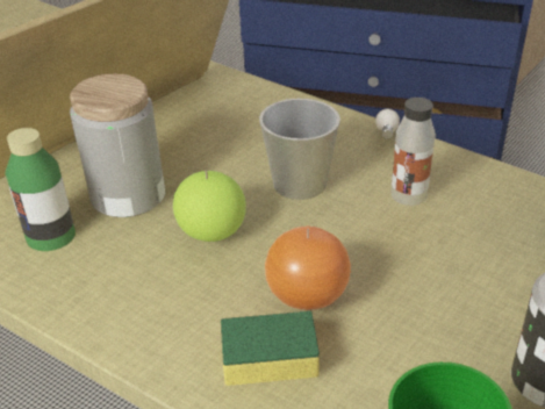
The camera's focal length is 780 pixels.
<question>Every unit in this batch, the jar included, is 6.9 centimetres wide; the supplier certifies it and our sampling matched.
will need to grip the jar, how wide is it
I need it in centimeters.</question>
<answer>6.9</answer>
